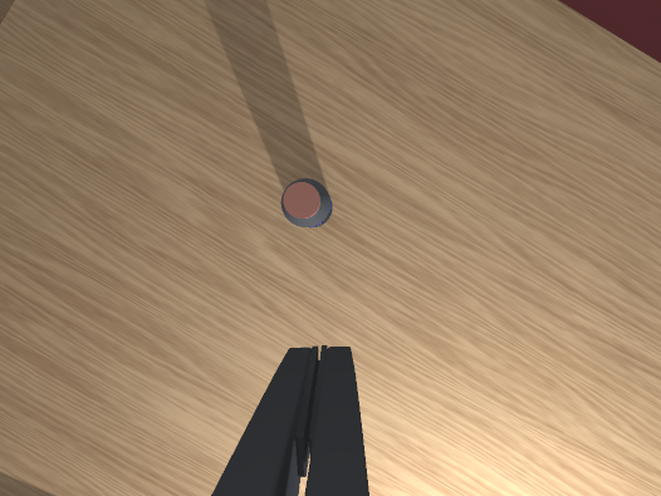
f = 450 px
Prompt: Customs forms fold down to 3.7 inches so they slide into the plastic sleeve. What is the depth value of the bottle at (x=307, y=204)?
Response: 14.6 inches.

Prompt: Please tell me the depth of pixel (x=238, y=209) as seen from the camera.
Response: 19.7 inches.

